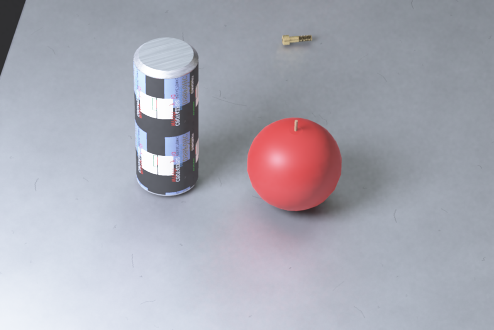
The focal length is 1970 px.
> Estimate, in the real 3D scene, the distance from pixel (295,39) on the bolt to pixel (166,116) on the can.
~0.26 m
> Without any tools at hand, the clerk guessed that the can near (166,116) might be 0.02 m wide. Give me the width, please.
~0.05 m
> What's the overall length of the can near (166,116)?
~0.14 m
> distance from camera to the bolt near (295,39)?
~1.84 m
